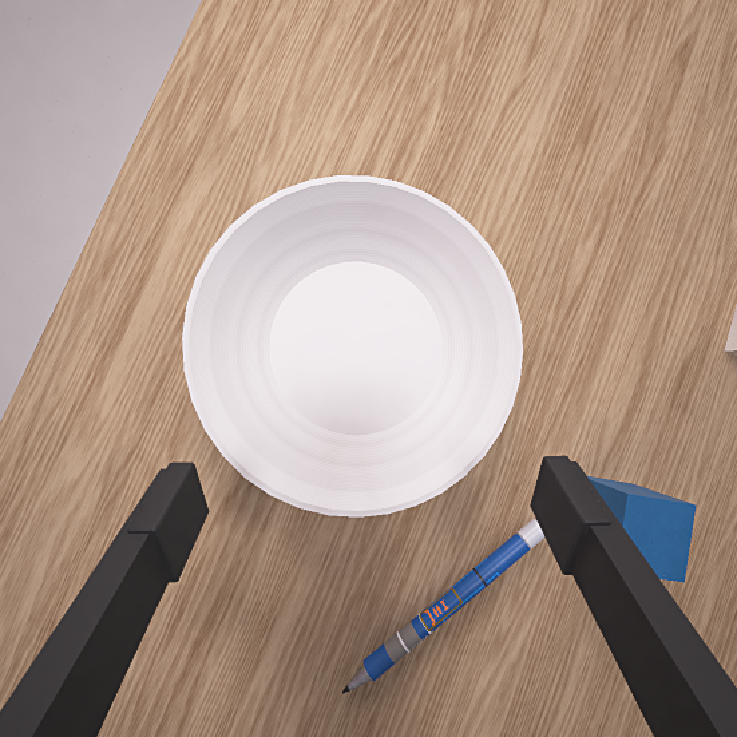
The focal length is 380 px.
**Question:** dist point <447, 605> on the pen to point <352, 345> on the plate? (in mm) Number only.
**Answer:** 149

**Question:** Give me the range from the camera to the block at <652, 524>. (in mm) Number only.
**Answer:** 190

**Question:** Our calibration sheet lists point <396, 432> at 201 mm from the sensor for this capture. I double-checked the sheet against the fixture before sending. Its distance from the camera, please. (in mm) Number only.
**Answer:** 201

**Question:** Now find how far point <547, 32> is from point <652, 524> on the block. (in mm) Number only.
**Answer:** 277

